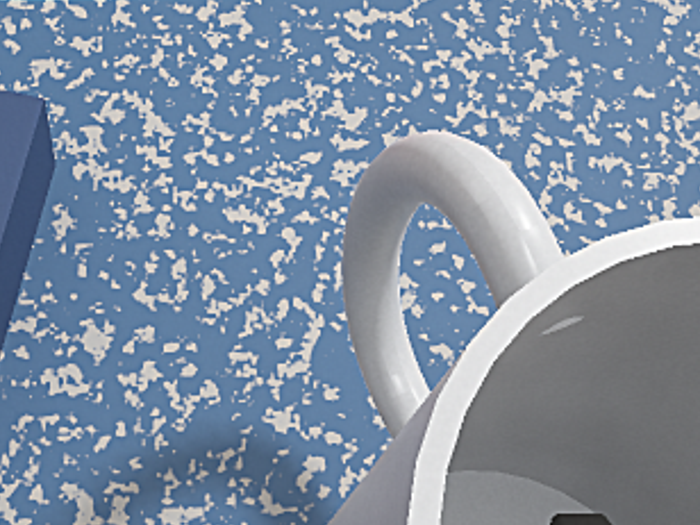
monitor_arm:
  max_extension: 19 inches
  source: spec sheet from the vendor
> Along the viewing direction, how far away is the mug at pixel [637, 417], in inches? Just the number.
6.9
